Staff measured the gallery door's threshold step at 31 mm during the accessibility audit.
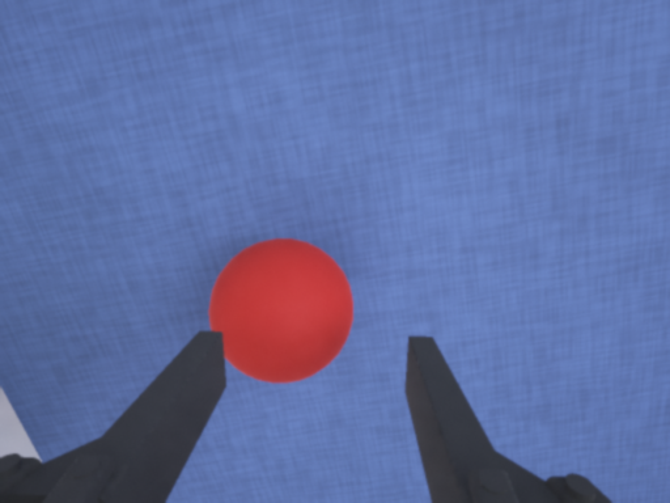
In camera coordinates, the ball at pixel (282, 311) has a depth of 141 mm.
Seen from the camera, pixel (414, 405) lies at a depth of 110 mm.
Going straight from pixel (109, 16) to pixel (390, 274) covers 184 mm.
